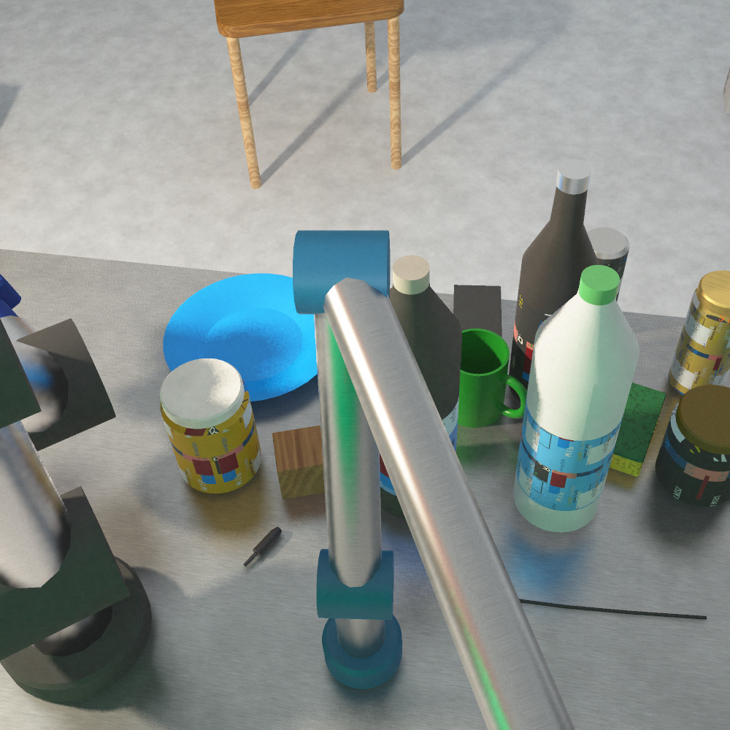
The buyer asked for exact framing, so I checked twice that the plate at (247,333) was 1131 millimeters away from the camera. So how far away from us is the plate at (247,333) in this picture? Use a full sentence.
The z-distance from the camera to the plate at (247,333) is 1131 millimeters.
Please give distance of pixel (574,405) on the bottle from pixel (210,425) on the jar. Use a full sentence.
The 3D distance between pixel (574,405) on the bottle and pixel (210,425) on the jar comes to 347 millimeters.
